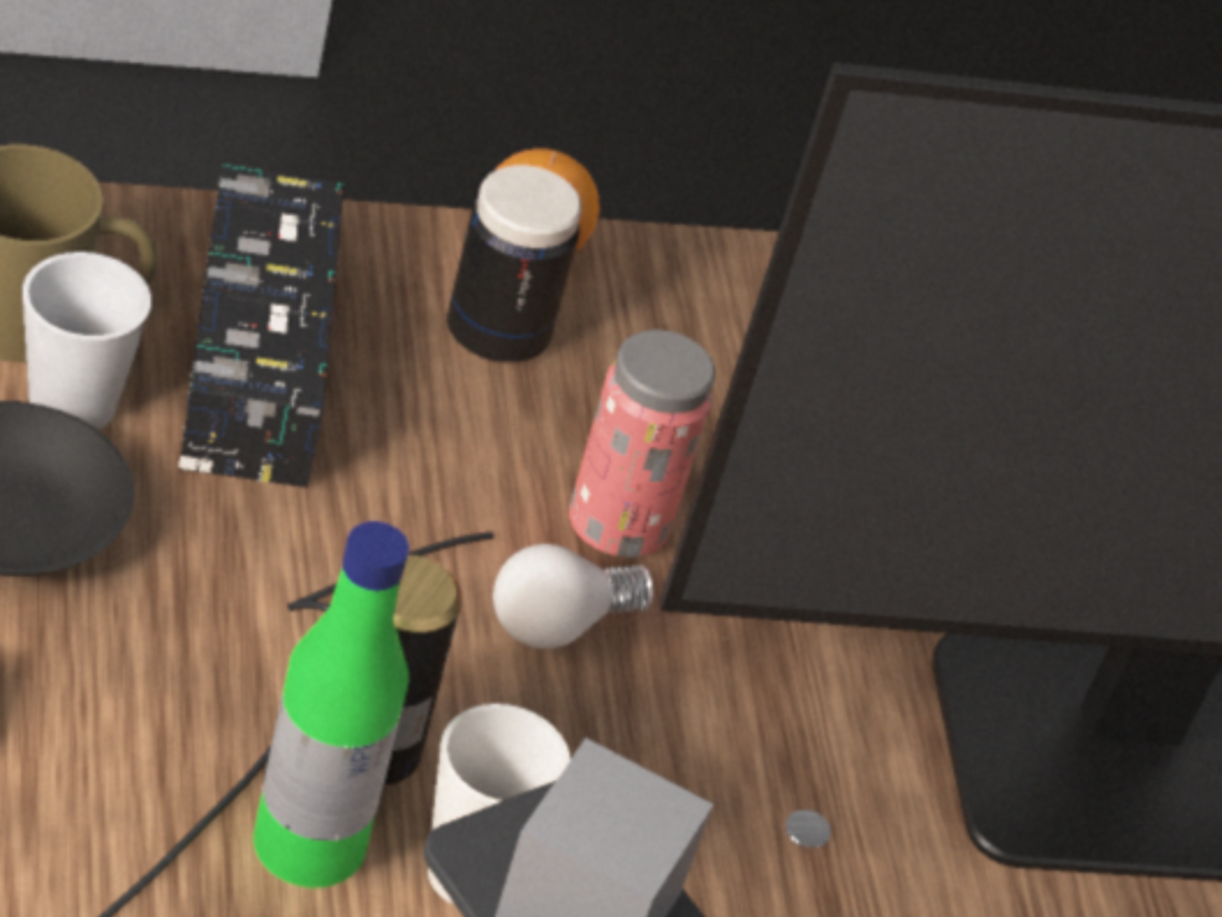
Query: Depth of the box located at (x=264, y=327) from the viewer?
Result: 6.2ft
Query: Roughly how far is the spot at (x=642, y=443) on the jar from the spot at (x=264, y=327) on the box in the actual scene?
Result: 0.8ft
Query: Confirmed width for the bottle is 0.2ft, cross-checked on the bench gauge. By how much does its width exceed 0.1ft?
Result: 0.1ft
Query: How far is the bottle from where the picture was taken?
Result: 5.4ft
